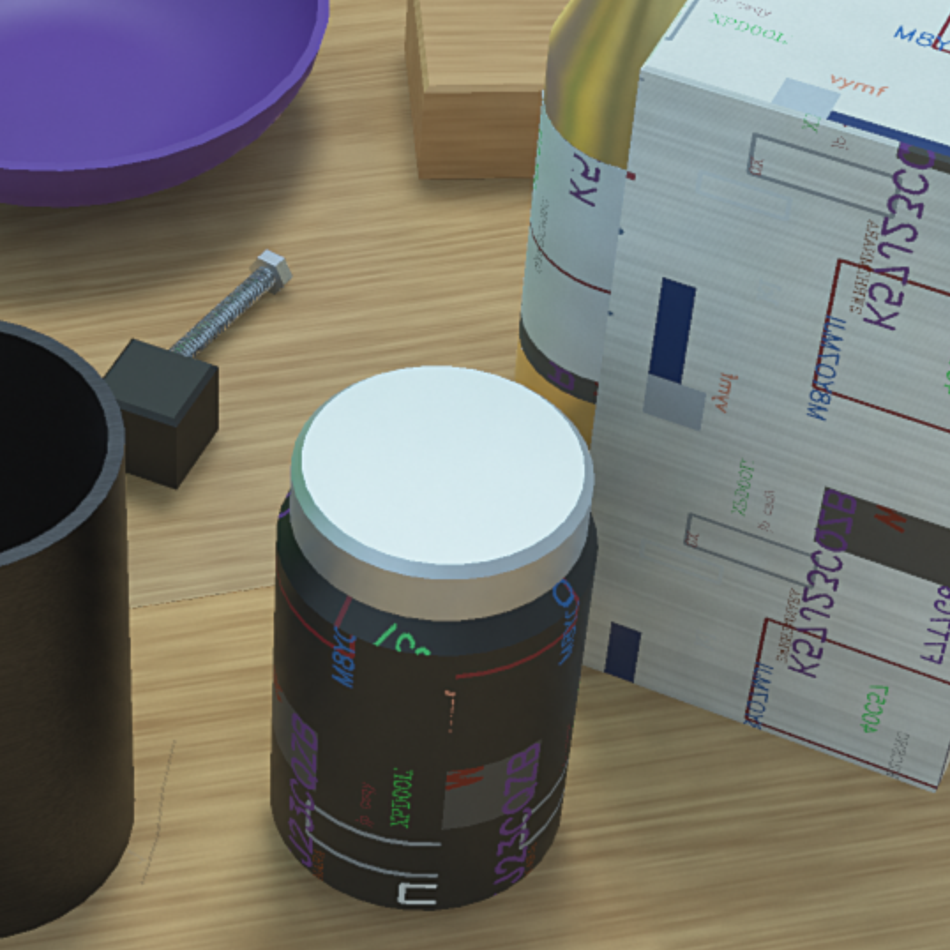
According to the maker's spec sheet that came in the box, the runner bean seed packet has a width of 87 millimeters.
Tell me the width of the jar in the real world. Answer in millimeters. 60 millimeters
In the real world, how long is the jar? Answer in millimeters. 113 millimeters
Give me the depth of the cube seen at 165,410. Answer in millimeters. 705 millimeters
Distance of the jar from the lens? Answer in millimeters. 572 millimeters
